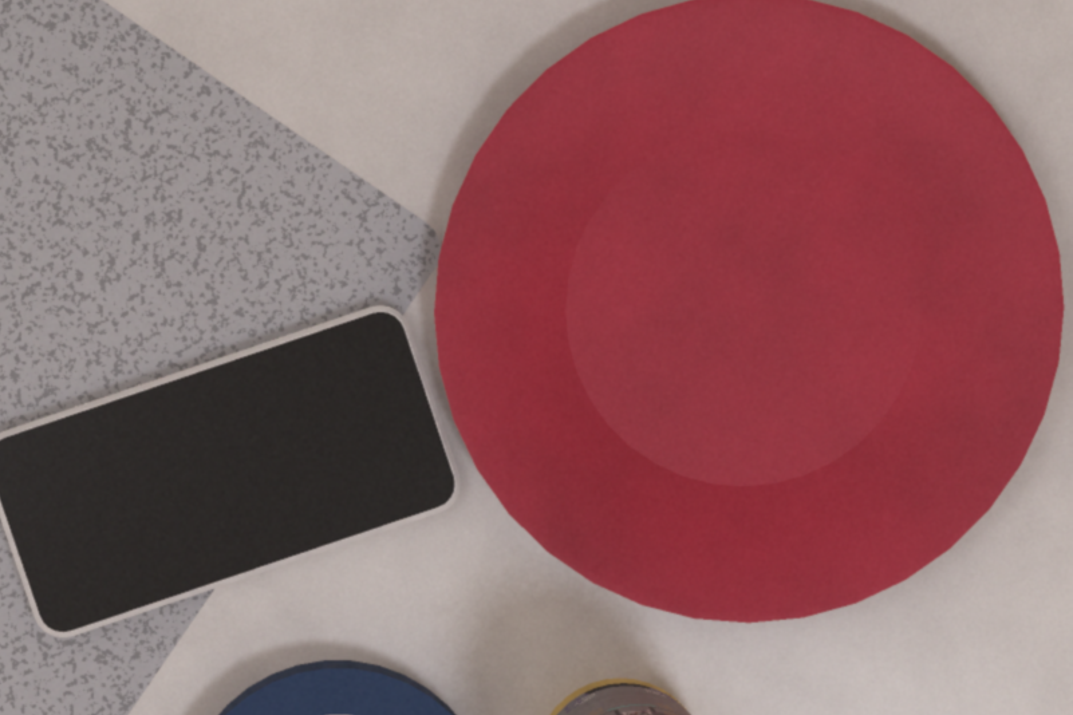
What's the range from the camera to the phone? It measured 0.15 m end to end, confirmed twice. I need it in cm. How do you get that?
Actual size ≈ 15.0 cm (from the question)
Edges: (10, 543), (433, 399)
Size in the image = √((433 - 10)² + (543 - 399)²) = 447 px
Focal length ≈ 4200 px
Distance = focal length × actual size / size in the image = 4200 × 15.0 / 447 = 140.9 cm
